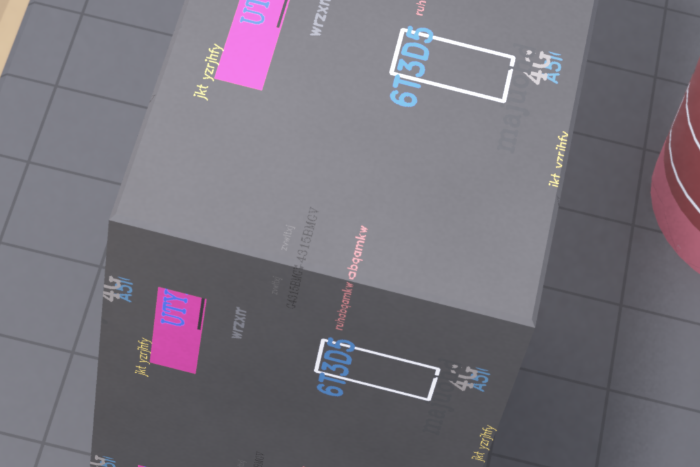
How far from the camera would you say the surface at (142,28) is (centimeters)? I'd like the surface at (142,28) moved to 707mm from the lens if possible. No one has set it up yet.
It's 62.7 centimeters away.

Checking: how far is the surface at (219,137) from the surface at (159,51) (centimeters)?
approx 29.1 centimeters

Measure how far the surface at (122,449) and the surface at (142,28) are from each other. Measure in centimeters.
Straight line: 26.6 centimeters.

